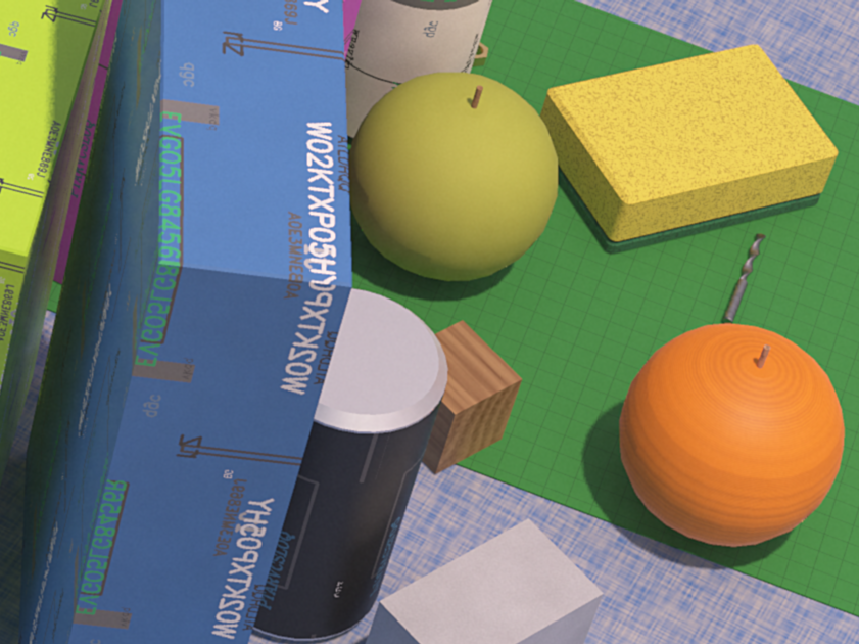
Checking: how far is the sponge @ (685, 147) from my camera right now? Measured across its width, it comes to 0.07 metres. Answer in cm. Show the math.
True span = 7.0 cm (given)
Opposite edges: (671, 61), (711, 229)
Span in pixels = sqrt((711 - 671)^2 + (229 - 61)^2) = 173 px
Focal length ≈ 3990 px
Distance = focal length * true span / span in pixels = 3990 * 7.0 / 173 = 161.4 cm
